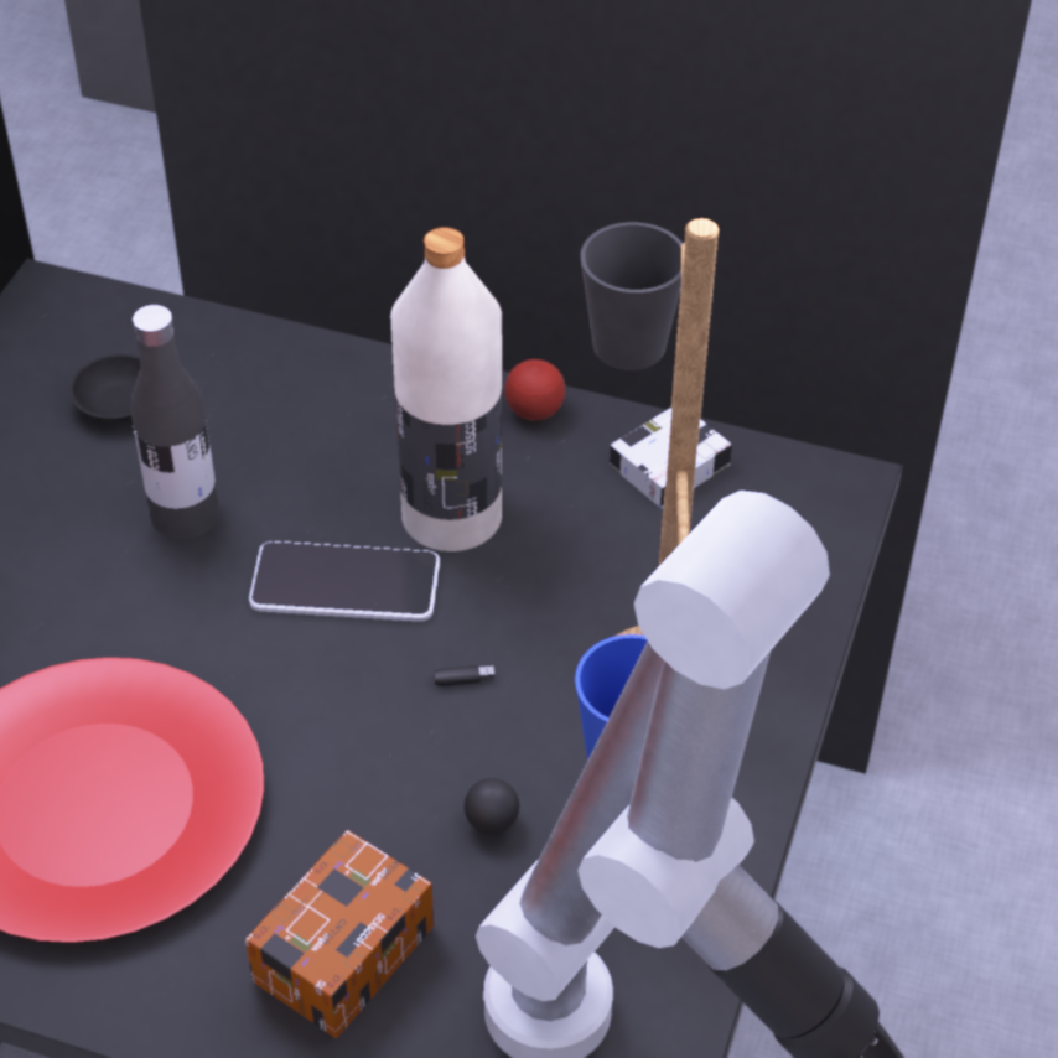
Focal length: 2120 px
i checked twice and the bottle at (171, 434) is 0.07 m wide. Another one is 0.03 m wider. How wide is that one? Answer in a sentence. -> That comes to 0.1 m.
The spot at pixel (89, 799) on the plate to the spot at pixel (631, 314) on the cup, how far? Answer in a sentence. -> Measured in 3D, the distance from the spot at pixel (89, 799) on the plate to the spot at pixel (631, 314) on the cup is 0.67 m.
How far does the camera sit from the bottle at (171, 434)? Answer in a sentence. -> Along the camera's viewing axis, the bottle at (171, 434) is 2.08 m out.
